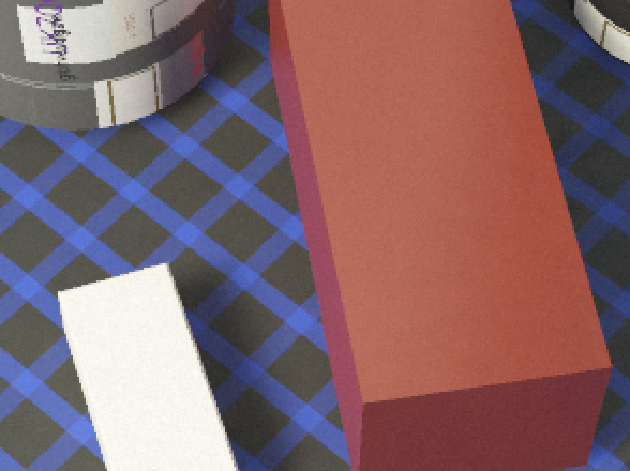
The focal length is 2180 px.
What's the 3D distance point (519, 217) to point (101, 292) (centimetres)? 8.9 cm
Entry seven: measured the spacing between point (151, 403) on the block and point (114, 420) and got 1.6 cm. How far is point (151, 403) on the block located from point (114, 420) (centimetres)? 1.6 cm
